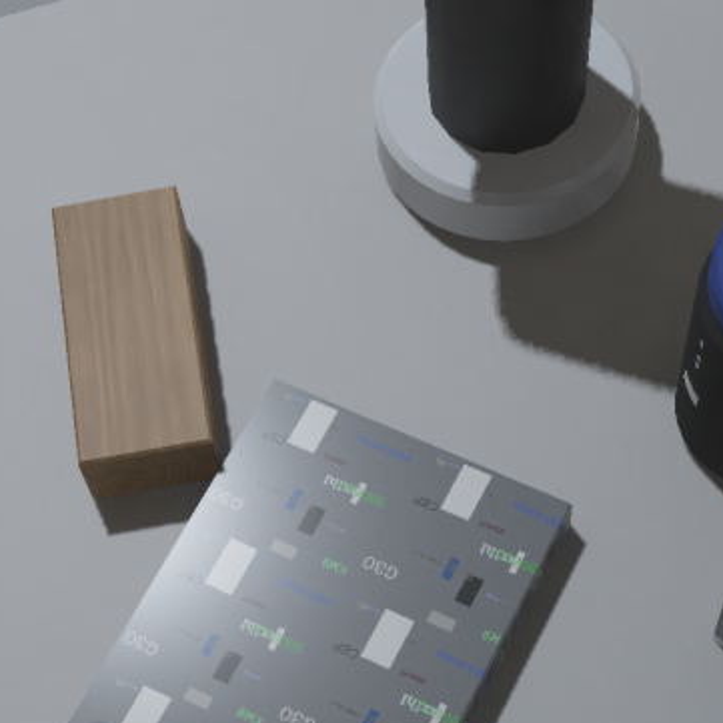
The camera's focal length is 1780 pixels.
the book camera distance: 70.4 cm
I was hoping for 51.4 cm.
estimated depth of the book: 70.4 cm
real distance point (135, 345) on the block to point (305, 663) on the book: 15.8 cm
